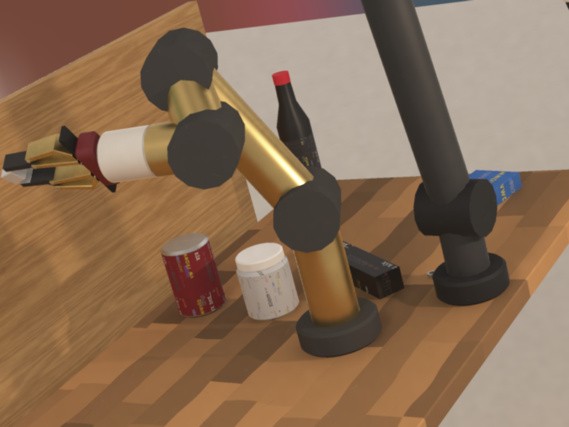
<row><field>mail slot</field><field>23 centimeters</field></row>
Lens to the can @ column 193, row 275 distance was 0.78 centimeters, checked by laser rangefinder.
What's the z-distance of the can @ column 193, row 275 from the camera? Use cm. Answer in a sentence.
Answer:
Roughly 188 centimeters. The 0.78 centimeters figure must have the wrong number or unit.
